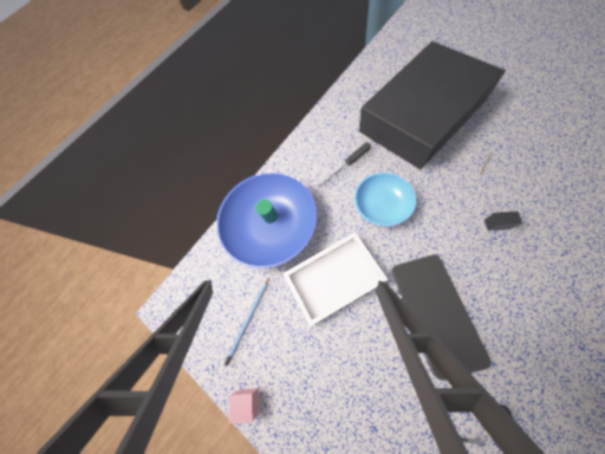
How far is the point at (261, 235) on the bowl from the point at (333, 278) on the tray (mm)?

146

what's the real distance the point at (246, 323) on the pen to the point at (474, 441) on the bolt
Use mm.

325

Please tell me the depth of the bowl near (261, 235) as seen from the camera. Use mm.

428

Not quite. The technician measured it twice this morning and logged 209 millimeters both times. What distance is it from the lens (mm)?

209

